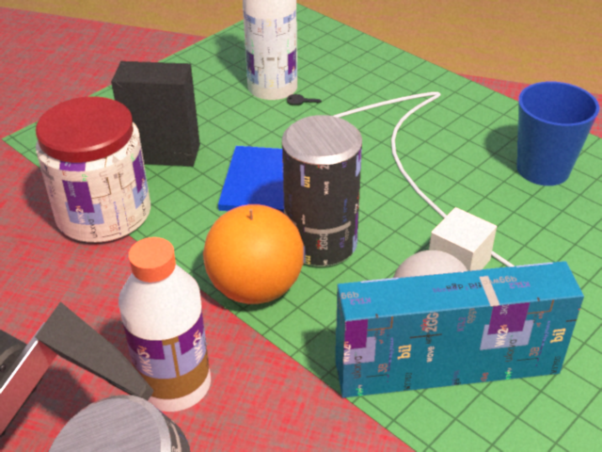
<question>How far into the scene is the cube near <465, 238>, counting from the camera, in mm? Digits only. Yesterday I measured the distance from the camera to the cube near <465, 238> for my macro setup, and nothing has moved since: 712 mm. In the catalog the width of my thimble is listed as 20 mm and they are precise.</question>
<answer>712</answer>
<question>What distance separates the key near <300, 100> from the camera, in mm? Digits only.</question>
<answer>938</answer>
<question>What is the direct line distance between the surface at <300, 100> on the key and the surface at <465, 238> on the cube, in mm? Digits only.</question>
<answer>305</answer>
